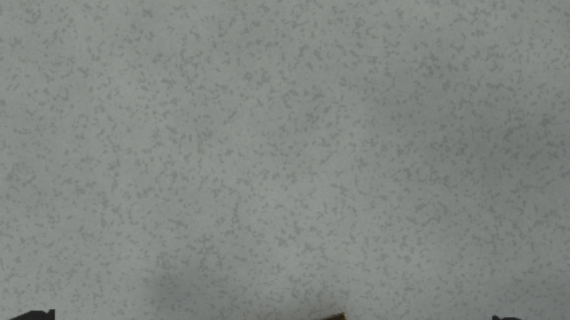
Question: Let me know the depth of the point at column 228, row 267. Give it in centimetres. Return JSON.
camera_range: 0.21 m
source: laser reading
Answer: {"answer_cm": 21}

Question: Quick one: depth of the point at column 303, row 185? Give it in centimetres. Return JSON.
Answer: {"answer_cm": 20.7}

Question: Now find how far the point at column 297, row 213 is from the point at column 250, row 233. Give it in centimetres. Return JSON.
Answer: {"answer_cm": 1.7}

